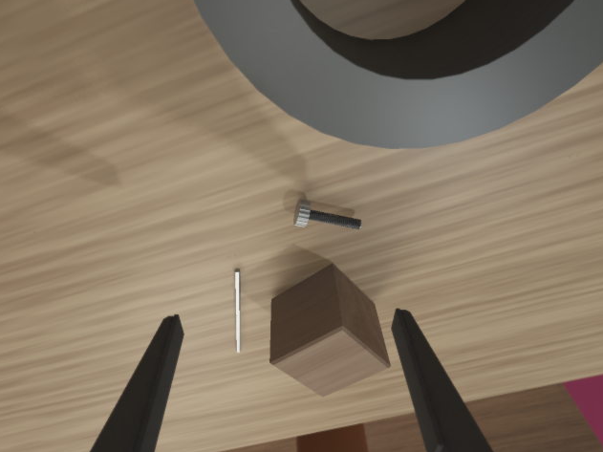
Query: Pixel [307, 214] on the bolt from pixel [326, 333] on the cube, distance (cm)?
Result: 5.3
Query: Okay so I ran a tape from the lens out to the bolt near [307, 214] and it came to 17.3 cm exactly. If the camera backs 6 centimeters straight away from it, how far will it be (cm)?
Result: 23.3
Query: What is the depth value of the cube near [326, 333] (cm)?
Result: 17.7
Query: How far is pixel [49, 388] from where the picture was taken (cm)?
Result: 27.2
